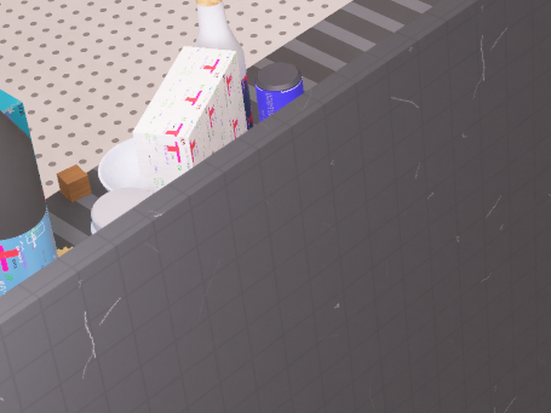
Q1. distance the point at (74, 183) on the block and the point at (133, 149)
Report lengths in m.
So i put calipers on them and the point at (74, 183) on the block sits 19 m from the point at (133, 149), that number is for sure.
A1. About 0.09 m, going by the photo. Is 19 m a typo?

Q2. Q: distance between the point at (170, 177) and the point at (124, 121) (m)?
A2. 1.8 m

